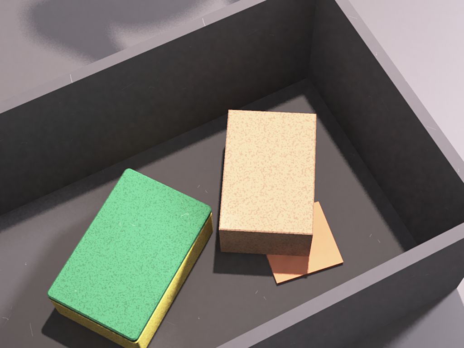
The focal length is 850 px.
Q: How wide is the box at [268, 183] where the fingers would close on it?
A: 0.06 m
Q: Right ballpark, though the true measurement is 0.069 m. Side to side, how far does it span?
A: 0.069 m
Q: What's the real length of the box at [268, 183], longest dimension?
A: 0.111 m
